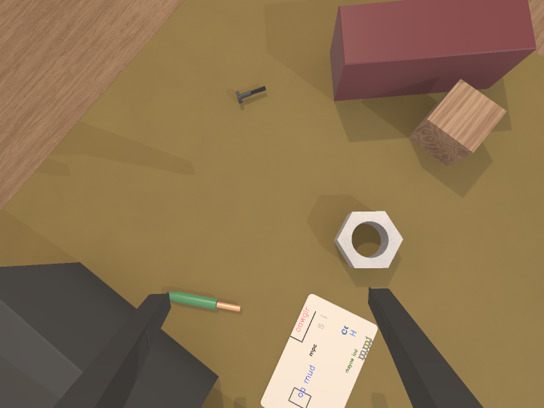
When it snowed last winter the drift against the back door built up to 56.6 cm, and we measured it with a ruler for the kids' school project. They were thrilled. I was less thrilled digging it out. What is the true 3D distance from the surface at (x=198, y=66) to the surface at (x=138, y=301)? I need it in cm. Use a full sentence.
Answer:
A string stretched from the surface at (x=198, y=66) to the surface at (x=138, y=301) would measure 19.3 cm.
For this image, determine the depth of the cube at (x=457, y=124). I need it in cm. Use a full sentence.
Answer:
The cube at (x=457, y=124) sits 21.8 cm from the camera.
